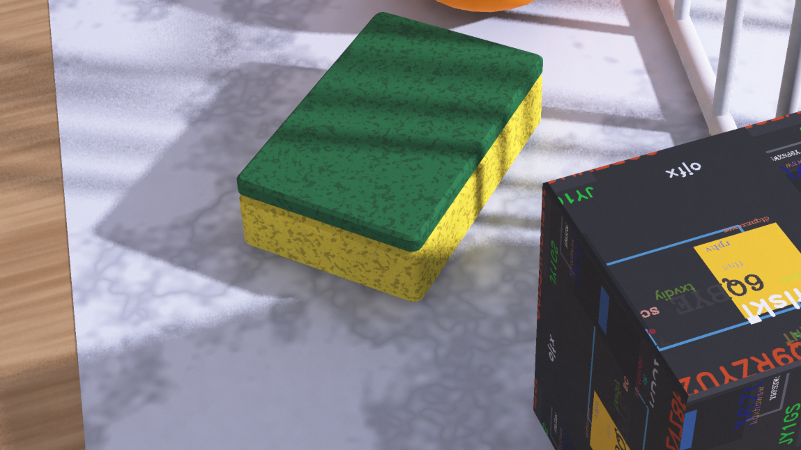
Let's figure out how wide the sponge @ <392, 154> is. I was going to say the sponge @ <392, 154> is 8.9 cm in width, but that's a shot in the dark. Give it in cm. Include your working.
Depth ~ 43.7 cm
Endpoints: (308, 92), (481, 208)
Size in pixels = sqrt((481 - 308)**2 + (208 - 92)**2) = 208 px
Focal length ~ 1520 px
Physical size = depth * size in pixels / focal length = 43.7 * 208 / 1520 = 6.0 cm
